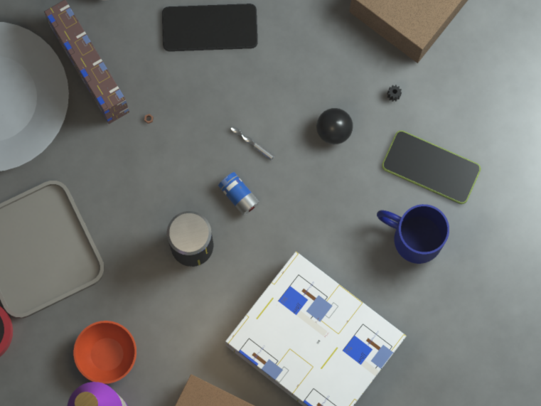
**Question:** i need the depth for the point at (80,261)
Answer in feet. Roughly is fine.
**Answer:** 9

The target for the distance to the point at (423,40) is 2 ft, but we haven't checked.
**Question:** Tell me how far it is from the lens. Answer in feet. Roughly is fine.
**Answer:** 9

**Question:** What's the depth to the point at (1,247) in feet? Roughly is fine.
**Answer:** 9

